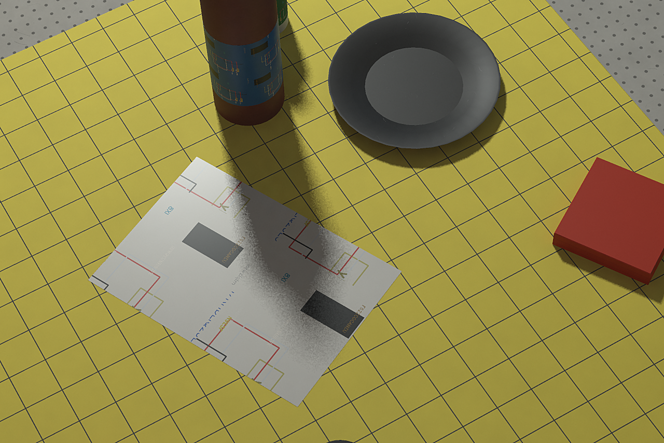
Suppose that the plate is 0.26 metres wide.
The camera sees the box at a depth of 2.38 metres.
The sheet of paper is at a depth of 2.38 metres.
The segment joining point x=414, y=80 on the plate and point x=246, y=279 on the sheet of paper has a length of 0.43 metres.
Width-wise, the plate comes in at 0.26 metres.
